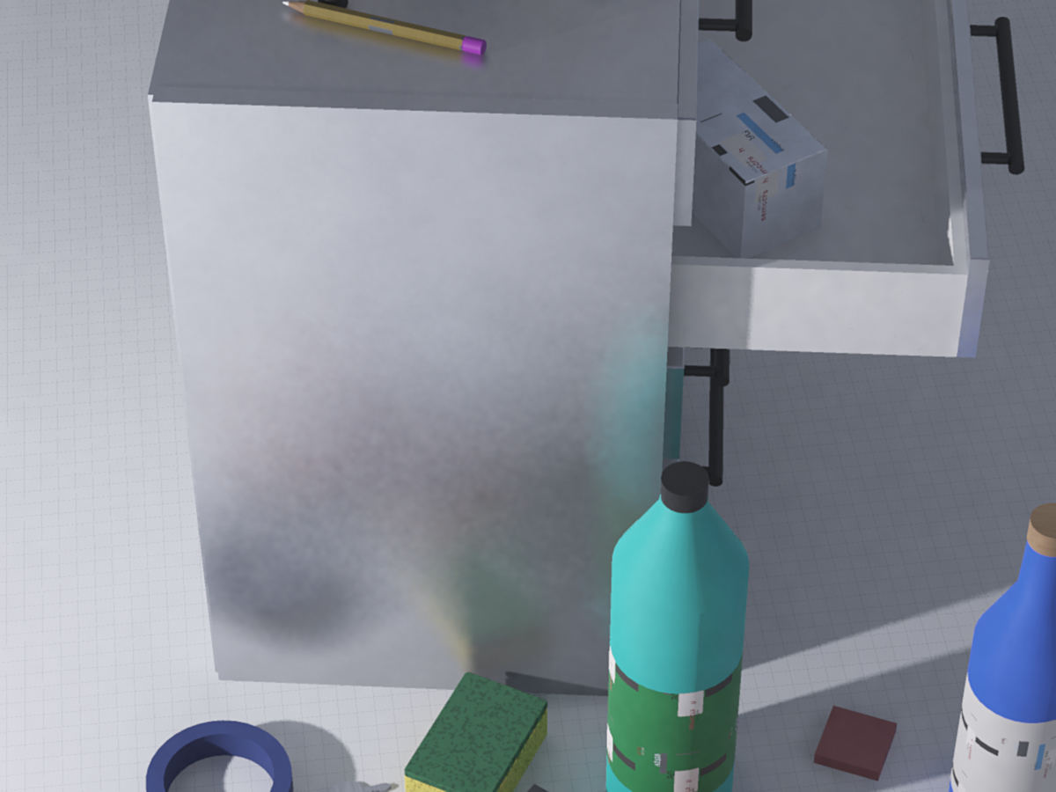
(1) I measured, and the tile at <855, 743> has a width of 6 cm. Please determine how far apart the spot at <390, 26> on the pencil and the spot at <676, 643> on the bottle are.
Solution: roughly 55 cm
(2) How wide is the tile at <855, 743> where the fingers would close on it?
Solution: 6 cm
